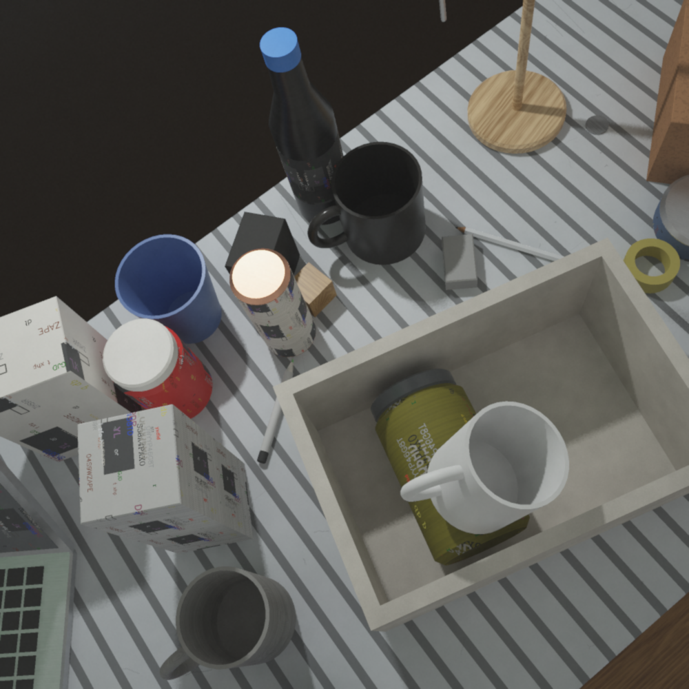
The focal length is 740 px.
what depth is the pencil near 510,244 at The depth is 0.741 m.
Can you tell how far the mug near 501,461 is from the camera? Roughly 0.586 m from the viewpoint.
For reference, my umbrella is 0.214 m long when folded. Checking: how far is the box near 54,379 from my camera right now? Approximately 0.578 m.
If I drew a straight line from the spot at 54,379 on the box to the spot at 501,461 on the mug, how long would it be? approx 0.359 m
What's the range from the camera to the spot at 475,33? It's roughly 1.431 m from the lens.
